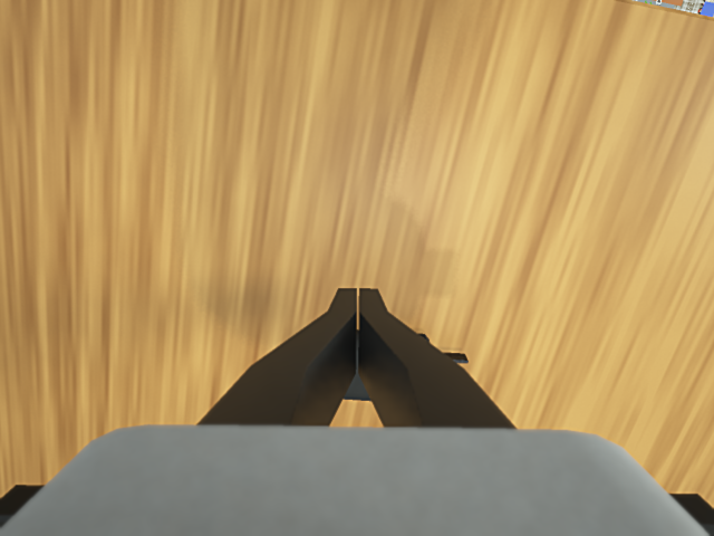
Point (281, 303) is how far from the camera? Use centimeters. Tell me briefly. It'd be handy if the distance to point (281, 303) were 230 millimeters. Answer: In camera coordinates, point (281, 303) has a depth of 17.5 cm.
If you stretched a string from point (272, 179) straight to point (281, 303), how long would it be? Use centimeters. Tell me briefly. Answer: The direct distance between point (272, 179) and point (281, 303) works out to 5.4 cm.
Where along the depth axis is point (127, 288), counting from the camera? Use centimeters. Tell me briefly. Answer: Measured from the camera, point (127, 288) is 17.7 cm away.
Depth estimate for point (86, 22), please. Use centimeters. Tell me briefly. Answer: Seen from the camera, point (86, 22) lies at a depth of 14.8 cm.
